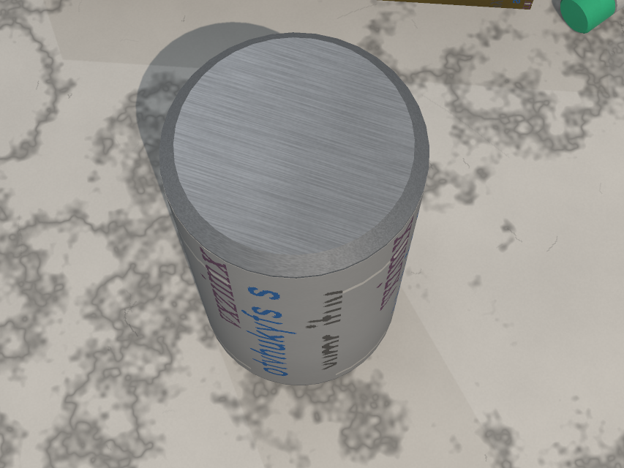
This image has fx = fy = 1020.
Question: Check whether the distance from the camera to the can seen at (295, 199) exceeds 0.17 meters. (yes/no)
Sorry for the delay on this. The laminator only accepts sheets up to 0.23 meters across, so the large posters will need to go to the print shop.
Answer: Yes.

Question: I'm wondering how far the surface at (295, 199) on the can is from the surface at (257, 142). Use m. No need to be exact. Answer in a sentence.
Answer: It comes to 0.02 meters.

